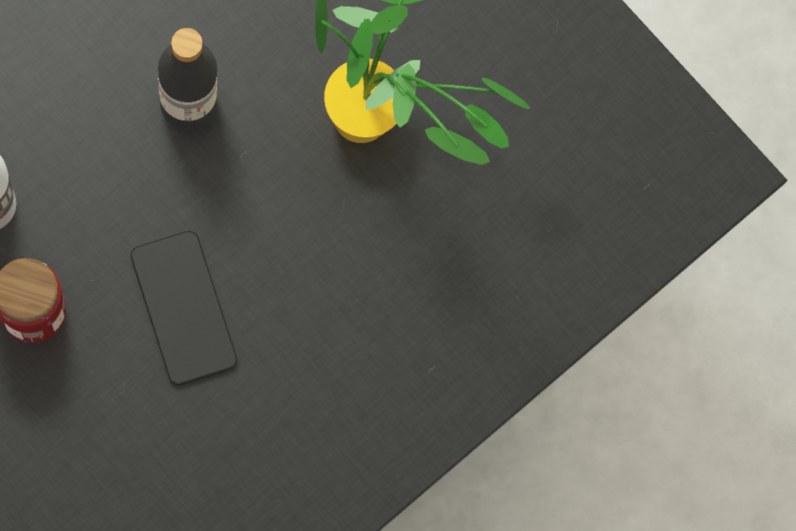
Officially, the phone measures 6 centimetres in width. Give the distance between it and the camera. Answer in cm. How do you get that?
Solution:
Actual size = 6.0 cm (from the question)
Edge pixels: (150, 318), (217, 297)
Size in pixels = √((217 − 150)² + (318 − 297)²) = 70 px
Focal length ≈ 2680 px
Depth = focal length × actual size ÷ size in pixels = 2680 × 6.0 ÷ 70 = 229.7 cm
